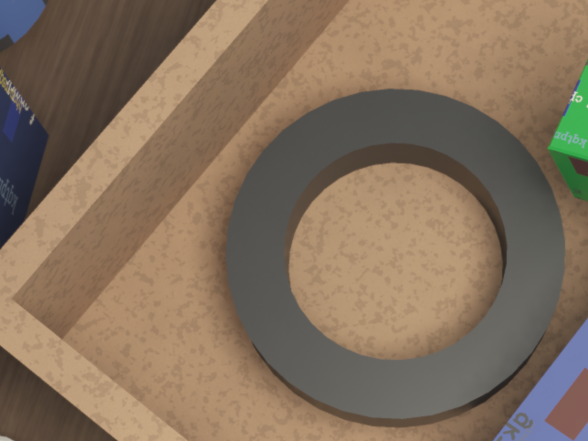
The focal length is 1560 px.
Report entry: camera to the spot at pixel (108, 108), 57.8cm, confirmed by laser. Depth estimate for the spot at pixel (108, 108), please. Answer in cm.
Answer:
57.8cm
